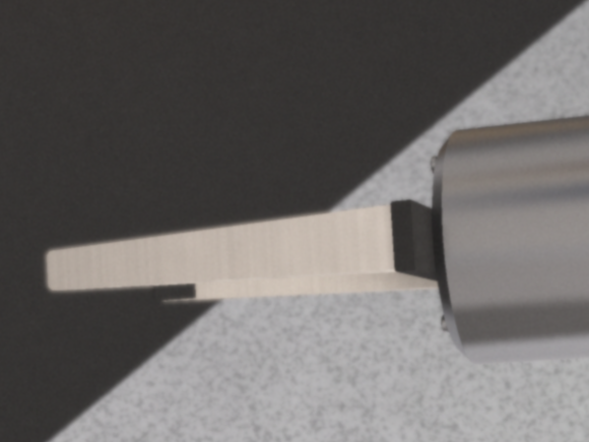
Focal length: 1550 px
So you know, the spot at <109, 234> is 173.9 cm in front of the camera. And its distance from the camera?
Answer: 173.9 cm
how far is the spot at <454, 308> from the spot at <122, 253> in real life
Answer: 8.2 cm
